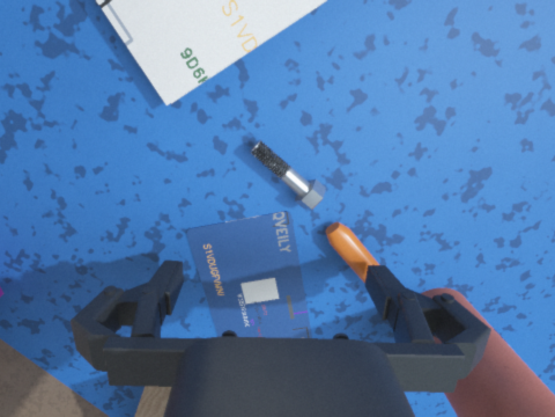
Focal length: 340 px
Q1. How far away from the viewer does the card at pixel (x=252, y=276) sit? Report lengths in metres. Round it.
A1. 0.18

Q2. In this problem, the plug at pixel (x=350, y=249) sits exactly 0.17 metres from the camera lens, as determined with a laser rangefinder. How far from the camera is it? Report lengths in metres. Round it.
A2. 0.17

